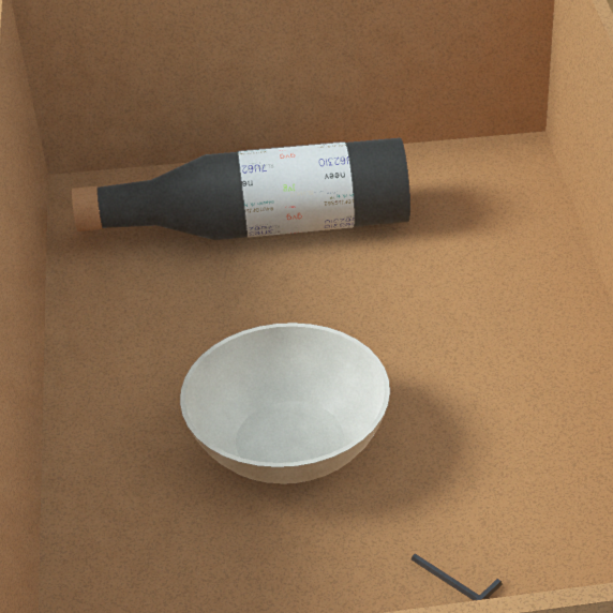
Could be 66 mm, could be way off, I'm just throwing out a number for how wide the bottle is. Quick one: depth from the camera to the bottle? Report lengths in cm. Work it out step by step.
Physical span ≈ 5.8 cm
Opposite edges: (237, 152), (244, 237)
Span in pixels = √((244 − 237)² + (237 − 152)²) = 85 px
Focal length ≈ 1520 px
Distance from the camera = focal length × physical span / span in pixels = 1520 × 5.8 / 85 = 103.7 cm
